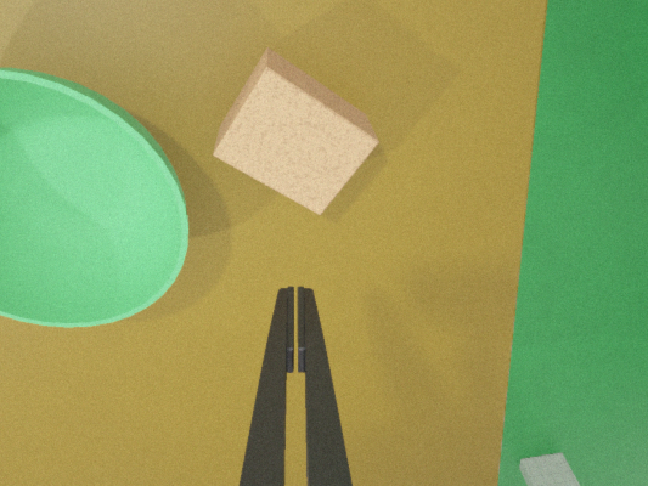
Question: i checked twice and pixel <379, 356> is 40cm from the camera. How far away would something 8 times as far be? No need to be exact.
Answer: 320cm

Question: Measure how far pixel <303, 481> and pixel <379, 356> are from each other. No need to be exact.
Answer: 21cm

